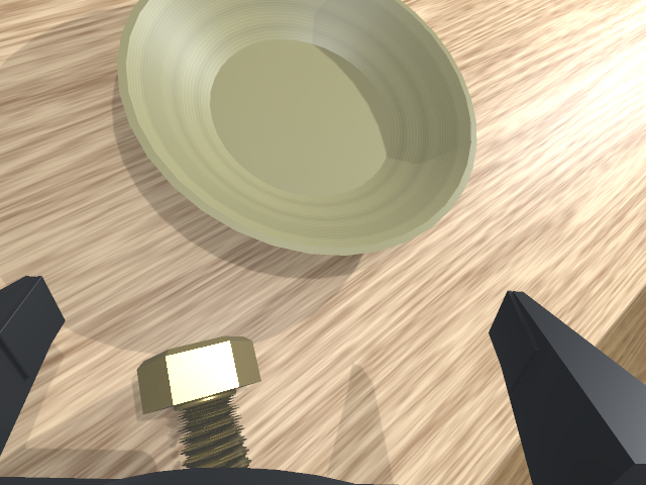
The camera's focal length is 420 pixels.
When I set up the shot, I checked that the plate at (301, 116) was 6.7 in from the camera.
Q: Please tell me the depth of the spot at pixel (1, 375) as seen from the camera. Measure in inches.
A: 3 in
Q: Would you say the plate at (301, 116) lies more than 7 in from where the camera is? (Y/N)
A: N
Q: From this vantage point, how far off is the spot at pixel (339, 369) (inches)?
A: 5.6 in
